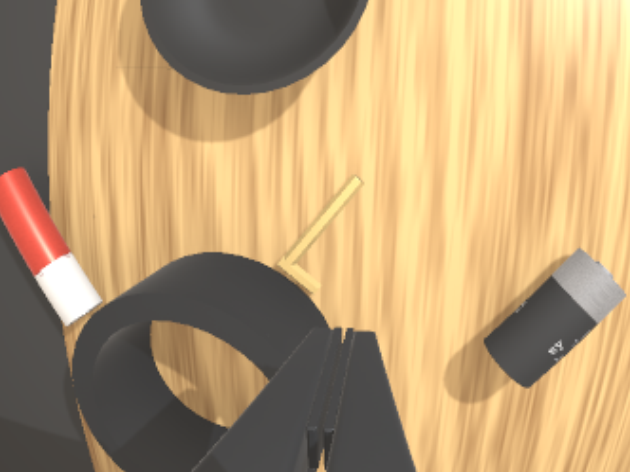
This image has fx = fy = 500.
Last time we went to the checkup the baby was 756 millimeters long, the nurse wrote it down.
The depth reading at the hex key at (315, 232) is 183 millimeters.
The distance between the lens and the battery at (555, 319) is 156 millimeters.
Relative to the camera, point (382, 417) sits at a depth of 76 millimeters.
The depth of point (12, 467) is 270 millimeters.
